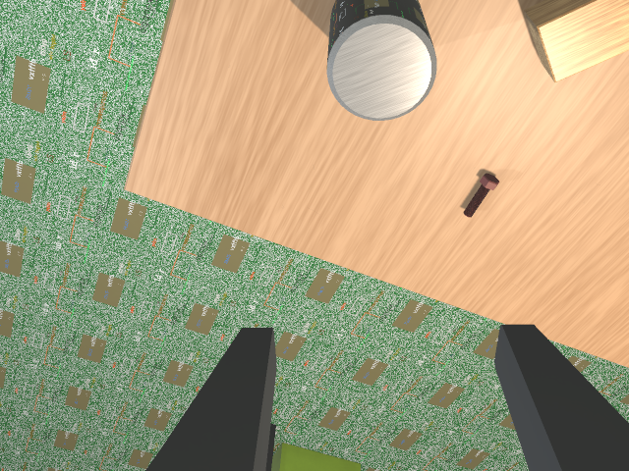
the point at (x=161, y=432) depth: 2166 millimeters.
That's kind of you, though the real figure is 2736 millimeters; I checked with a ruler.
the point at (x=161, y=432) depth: 2736 millimeters.
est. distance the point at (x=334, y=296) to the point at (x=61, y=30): 1225 millimeters.
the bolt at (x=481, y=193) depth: 710 millimeters.
